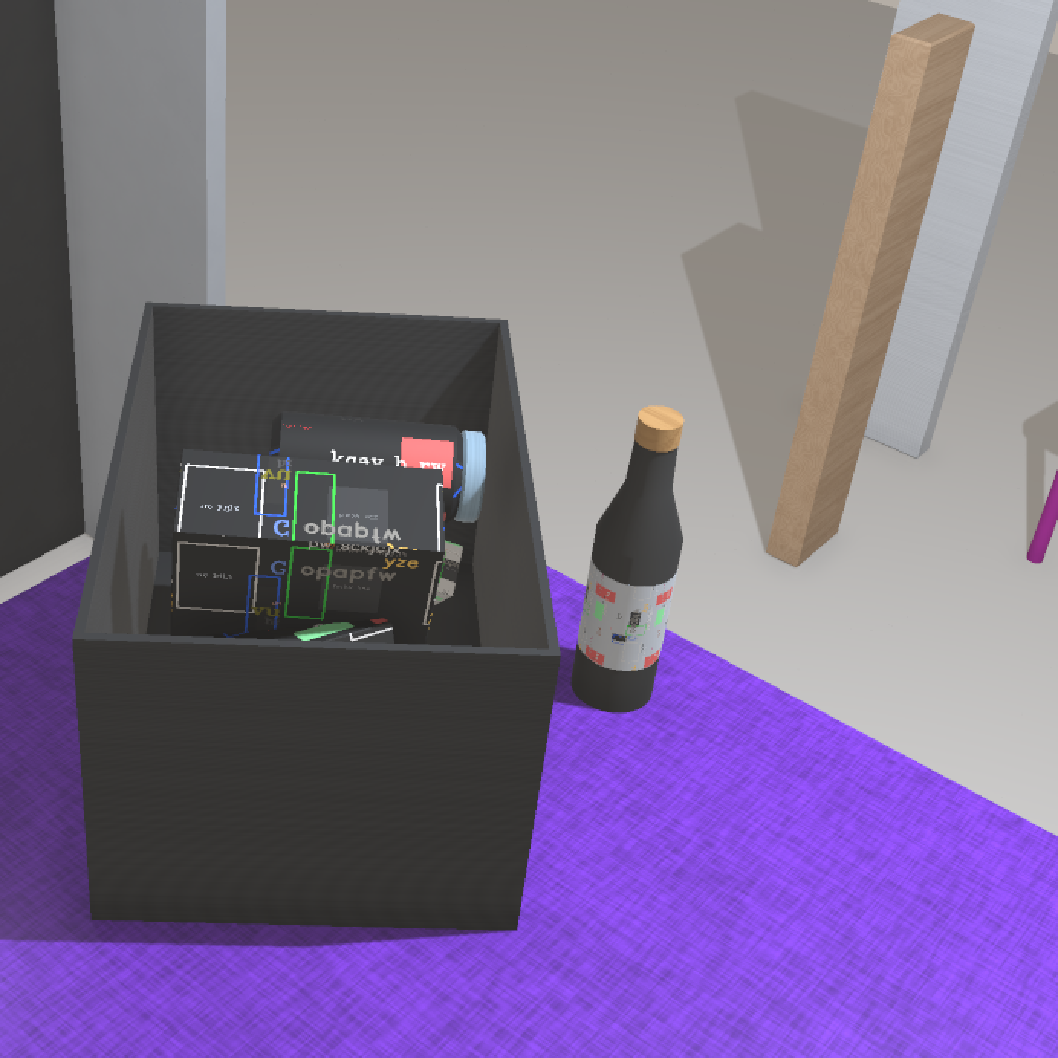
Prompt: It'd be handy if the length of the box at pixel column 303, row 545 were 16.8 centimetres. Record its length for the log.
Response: 15.9 centimetres

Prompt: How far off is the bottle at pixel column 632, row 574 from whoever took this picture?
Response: 111 centimetres

